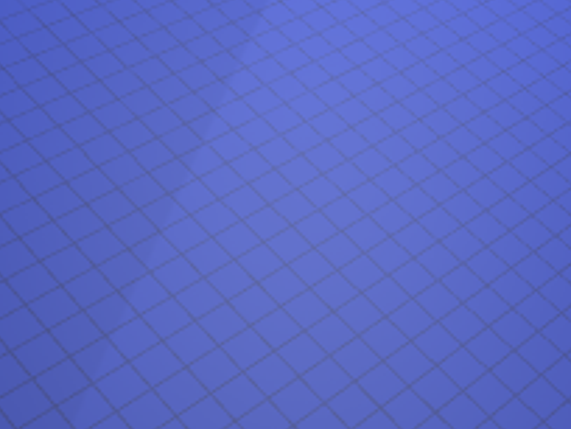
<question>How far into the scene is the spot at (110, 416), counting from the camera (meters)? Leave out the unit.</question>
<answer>0.231</answer>
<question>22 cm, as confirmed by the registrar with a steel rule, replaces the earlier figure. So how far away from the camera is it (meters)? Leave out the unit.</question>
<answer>0.22</answer>
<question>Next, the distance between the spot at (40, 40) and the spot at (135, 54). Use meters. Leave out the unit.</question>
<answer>0.026</answer>
